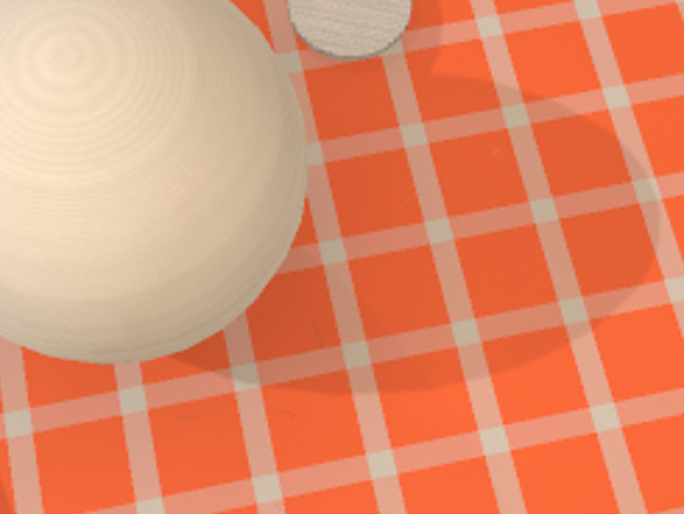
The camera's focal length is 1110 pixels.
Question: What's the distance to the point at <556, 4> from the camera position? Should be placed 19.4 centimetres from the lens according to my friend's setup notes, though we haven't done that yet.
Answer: around 23.8 centimetres

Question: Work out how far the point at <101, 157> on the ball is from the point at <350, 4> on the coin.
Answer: around 9.7 centimetres

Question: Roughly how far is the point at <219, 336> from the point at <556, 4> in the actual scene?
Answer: around 10.1 centimetres

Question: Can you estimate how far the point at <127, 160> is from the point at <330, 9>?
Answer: around 9.3 centimetres

